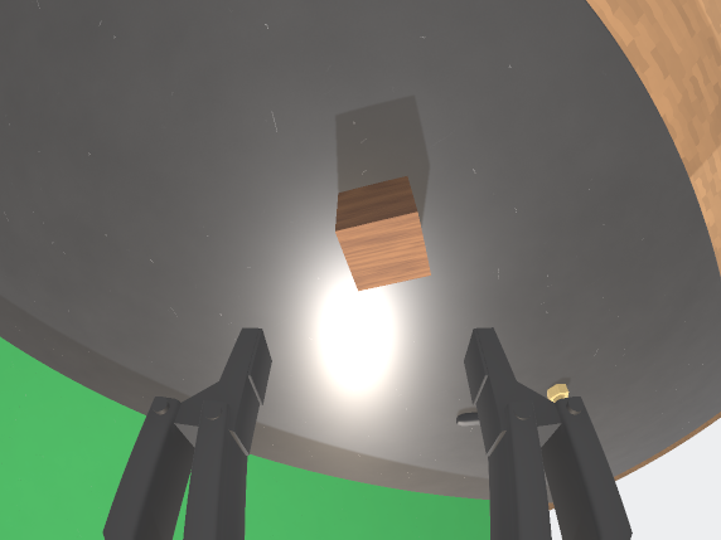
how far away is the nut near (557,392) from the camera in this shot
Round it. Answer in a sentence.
Its depth is about 30cm.
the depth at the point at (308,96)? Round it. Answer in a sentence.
It's about 15cm away.
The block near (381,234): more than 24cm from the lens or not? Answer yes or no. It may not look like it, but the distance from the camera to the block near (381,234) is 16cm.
no
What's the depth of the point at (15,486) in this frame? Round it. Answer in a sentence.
The camera is 28cm from the point at (15,486).
